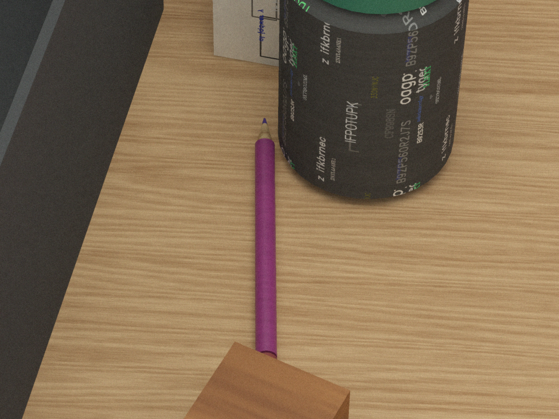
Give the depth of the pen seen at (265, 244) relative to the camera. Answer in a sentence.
The z-distance from the camera to the pen seen at (265, 244) is 76.1 centimetres.

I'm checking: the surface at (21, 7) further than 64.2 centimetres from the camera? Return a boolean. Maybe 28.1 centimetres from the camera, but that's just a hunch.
True

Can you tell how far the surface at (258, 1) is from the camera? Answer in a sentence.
Measured from the camera, the surface at (258, 1) is 80.5 centimetres away.

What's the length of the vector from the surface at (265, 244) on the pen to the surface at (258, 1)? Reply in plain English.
Straight-line distance, the surface at (265, 244) on the pen to the surface at (258, 1): 10.5 centimetres.

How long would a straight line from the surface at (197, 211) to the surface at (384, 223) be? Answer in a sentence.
The straight-line distance between the surface at (197, 211) and the surface at (384, 223) is 7.2 centimetres.

